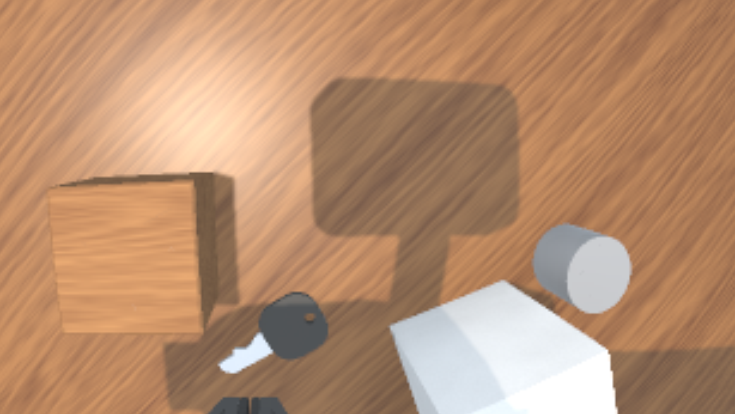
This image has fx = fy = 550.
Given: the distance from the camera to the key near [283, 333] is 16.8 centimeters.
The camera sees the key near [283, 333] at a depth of 16.8 centimeters.
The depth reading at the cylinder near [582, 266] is 15.8 centimeters.
